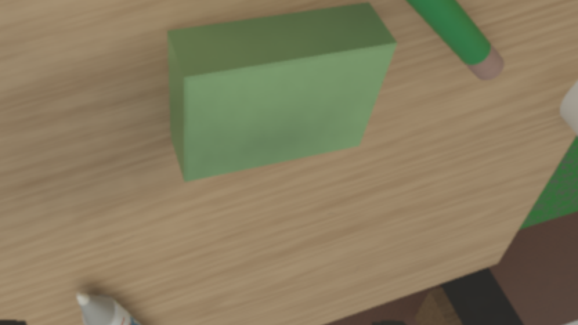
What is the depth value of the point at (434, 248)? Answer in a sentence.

The point at (434, 248) has a depth from the camera of 35.8 cm.

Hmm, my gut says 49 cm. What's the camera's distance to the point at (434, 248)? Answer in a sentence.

The point at (434, 248) is at a depth of 35.8 cm.

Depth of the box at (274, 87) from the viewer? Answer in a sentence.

In camera coordinates, the box at (274, 87) has a depth of 16 cm.

